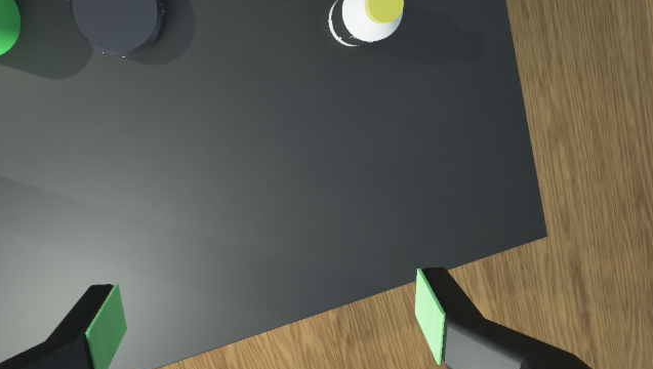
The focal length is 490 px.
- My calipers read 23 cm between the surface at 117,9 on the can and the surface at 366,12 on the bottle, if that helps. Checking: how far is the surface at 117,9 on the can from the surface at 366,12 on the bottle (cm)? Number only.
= 23
